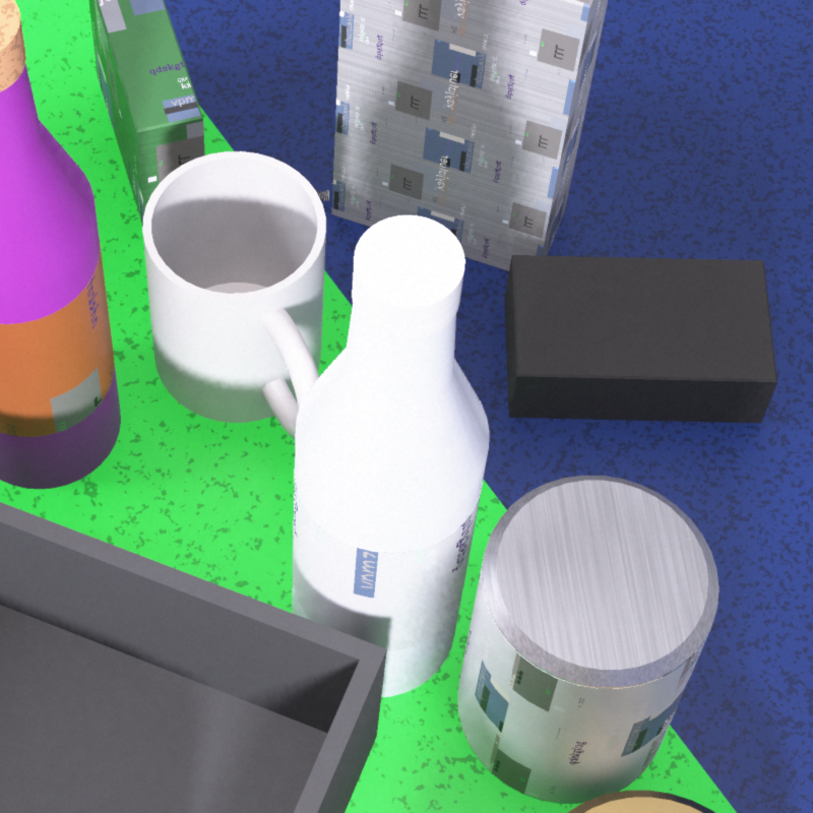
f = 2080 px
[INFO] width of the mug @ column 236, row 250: 64 millimeters
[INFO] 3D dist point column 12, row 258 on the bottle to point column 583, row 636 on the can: 216 millimeters
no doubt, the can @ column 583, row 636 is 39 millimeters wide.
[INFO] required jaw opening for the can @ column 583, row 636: 39 millimeters
